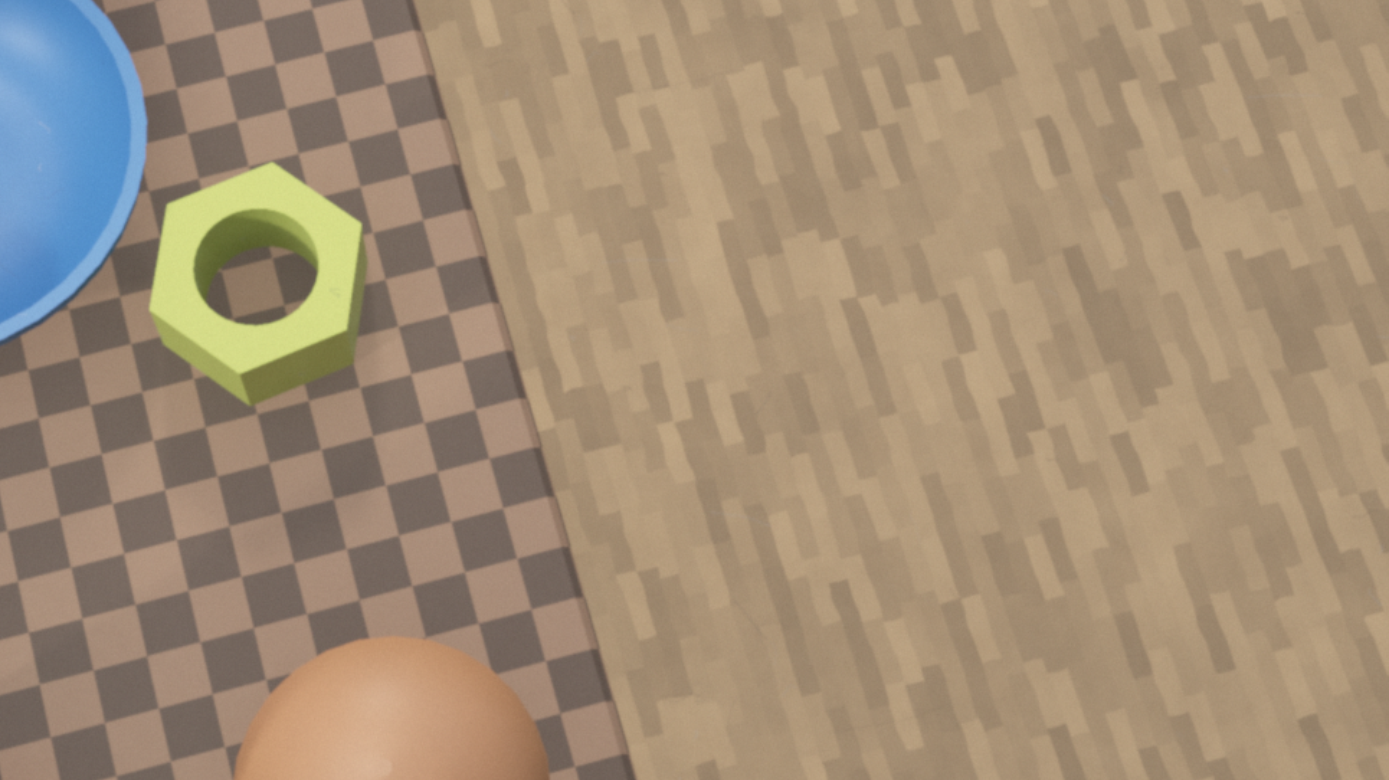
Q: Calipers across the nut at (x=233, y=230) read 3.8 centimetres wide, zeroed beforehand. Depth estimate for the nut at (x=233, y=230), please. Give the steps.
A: Actual span ≈ 3.8 cm, as given
Edge pixels: (157, 326), (363, 242)
Span in the image = sqrt((363 - 157)^2 + (326 - 242)^2) = 222 px
Focal length ≈ 2580 px
Depth = focal length * actual span / span in the image = 2580 * 3.8 / 222 = 44.2 cm
